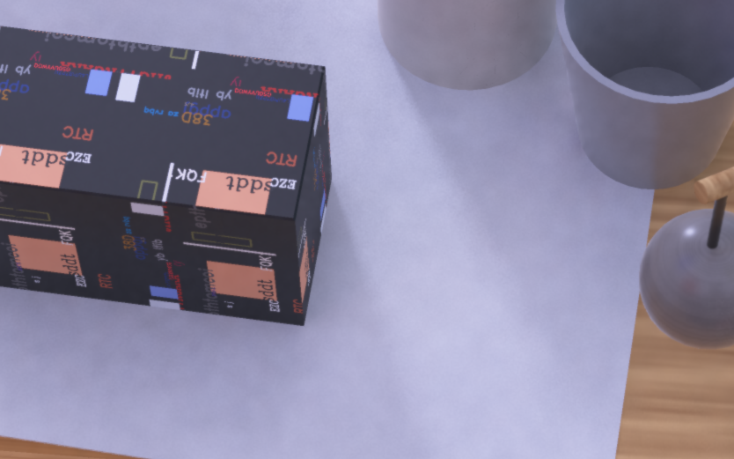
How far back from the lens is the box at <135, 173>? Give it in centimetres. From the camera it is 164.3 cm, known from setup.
164.3
